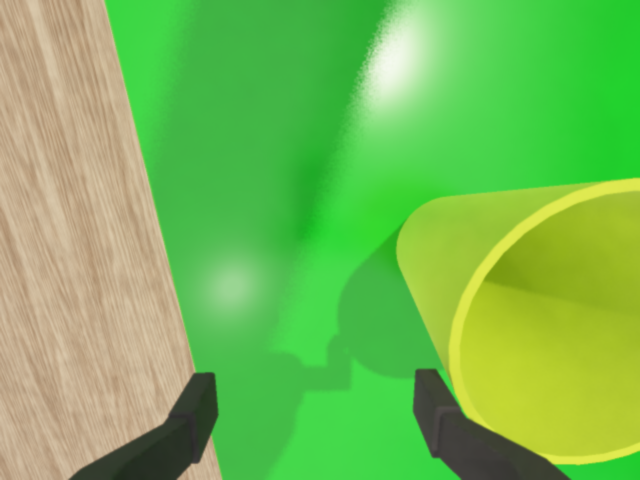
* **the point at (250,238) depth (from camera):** 17.9 cm
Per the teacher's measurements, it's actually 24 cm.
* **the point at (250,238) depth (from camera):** 24 cm
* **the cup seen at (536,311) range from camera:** 19.5 cm
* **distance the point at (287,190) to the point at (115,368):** 185.8 cm
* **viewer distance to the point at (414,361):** 27 cm
